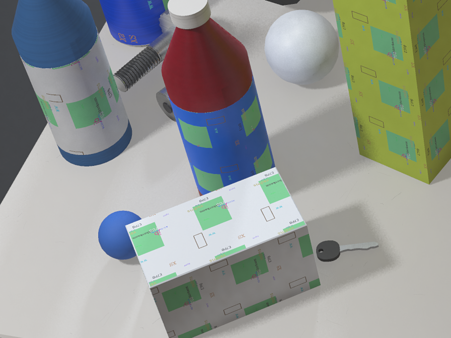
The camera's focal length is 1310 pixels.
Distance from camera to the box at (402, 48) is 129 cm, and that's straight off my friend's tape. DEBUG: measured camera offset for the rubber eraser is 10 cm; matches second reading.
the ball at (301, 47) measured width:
9 cm
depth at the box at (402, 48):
129 cm
